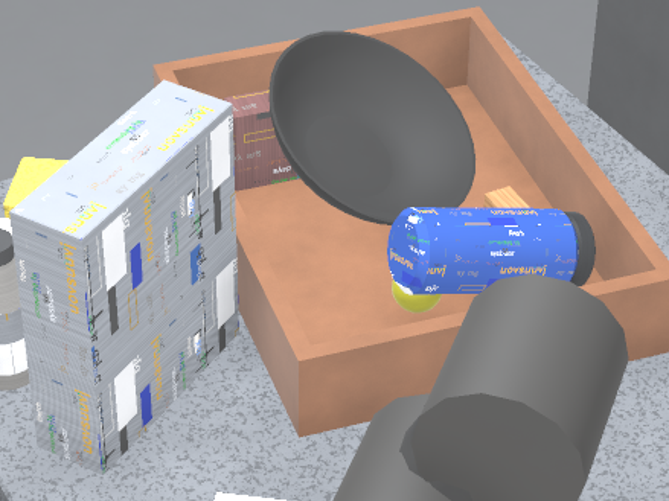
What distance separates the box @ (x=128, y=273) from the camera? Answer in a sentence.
The camera sees the box @ (x=128, y=273) at a depth of 1385 mm.

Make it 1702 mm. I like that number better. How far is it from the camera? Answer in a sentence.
The scene depth at the box @ (x=128, y=273) is 1385 mm.

